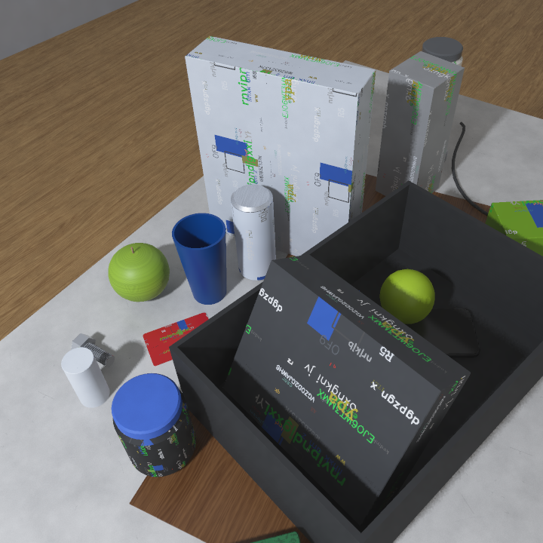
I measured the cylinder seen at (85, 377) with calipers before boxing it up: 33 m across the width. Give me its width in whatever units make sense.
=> 33 m can't be right. It looks like about 33 millimeters.
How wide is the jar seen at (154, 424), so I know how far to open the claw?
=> 70 millimeters
